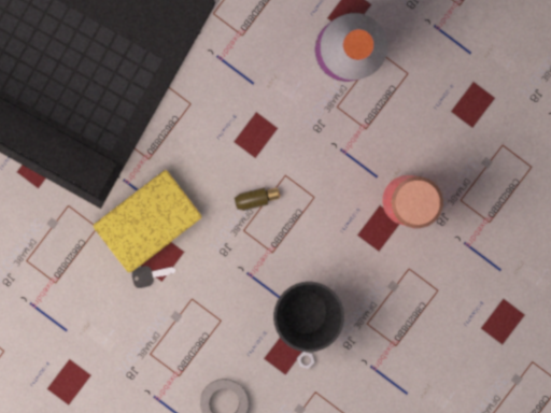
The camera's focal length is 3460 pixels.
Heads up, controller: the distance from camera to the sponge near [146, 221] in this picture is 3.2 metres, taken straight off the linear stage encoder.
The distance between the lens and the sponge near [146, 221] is 3.2 metres.
